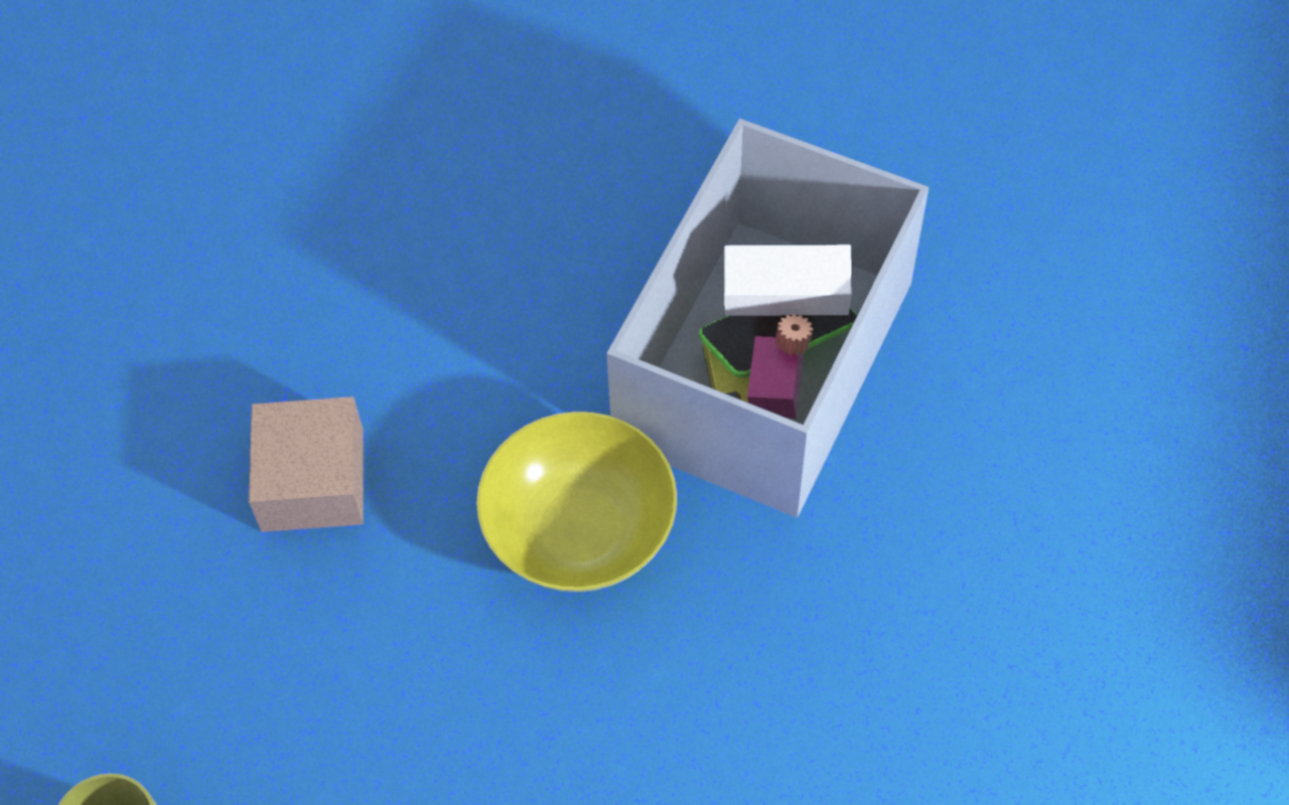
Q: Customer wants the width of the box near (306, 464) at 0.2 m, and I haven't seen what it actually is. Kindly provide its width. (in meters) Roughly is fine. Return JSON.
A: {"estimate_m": 0.1}
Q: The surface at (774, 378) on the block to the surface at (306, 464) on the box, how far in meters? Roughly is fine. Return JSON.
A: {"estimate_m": 0.5}
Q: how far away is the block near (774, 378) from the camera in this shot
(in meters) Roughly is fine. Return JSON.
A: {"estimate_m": 1.9}
